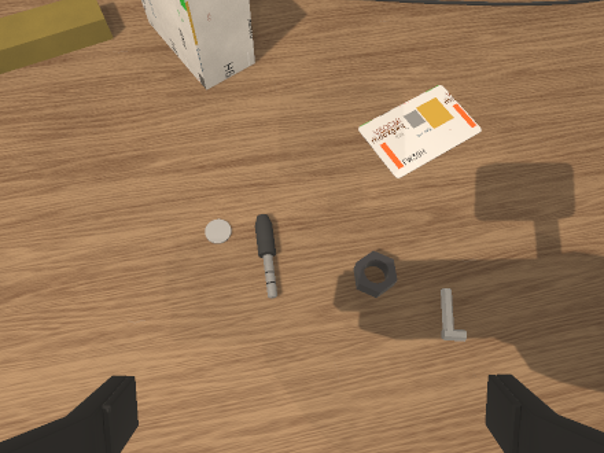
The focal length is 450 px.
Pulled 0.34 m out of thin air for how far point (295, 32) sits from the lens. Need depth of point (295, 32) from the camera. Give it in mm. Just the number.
400
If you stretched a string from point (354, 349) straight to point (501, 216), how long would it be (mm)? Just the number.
149
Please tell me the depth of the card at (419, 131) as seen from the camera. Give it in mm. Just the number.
361
